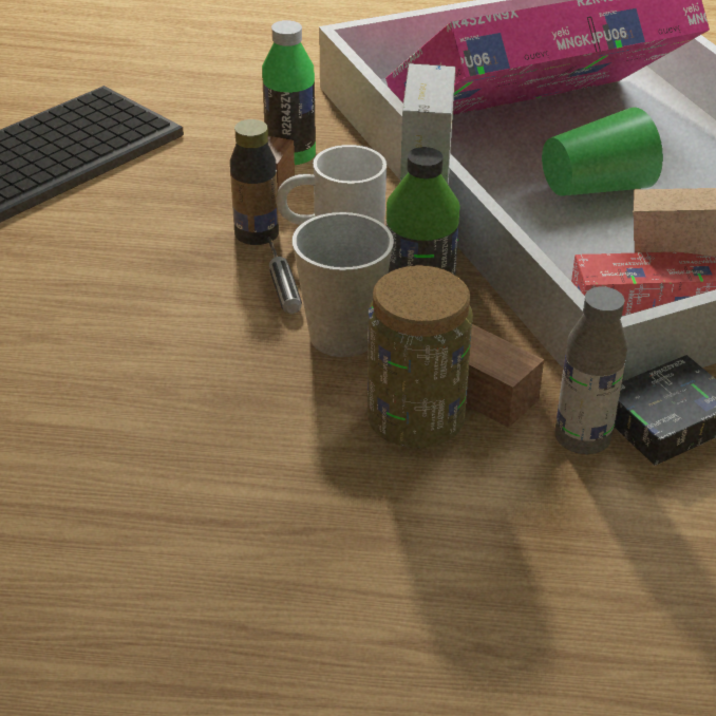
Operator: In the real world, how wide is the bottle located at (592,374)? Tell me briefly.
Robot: Somewhere near 0.046m.
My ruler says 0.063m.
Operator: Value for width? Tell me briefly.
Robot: 0.063m
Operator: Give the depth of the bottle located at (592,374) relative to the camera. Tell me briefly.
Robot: The depth is 1.384m.
